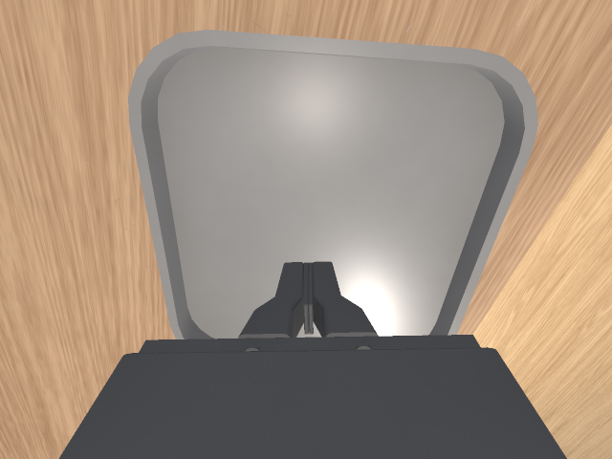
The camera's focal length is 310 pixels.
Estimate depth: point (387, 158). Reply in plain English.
It's roughly 0.196 meters from the lens.

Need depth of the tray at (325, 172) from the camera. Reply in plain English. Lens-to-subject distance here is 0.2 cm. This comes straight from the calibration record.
That 0.2 cm doesn't fit this picture. I'd estimate 0.202 meters.

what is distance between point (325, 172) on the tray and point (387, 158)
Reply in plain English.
Around 0.04 meters, point to point.

